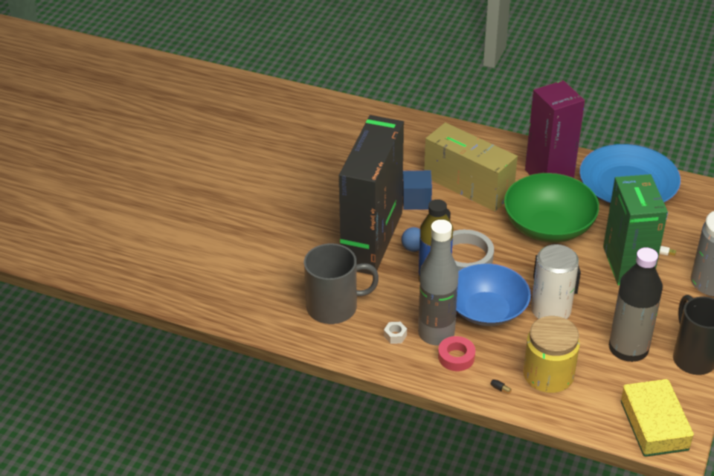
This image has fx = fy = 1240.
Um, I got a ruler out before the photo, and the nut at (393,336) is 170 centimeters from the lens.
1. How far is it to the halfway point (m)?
0.85 meters
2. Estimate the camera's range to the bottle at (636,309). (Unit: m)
approximately 1.61 meters
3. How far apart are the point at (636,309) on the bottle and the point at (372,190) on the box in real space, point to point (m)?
approximately 0.39 meters
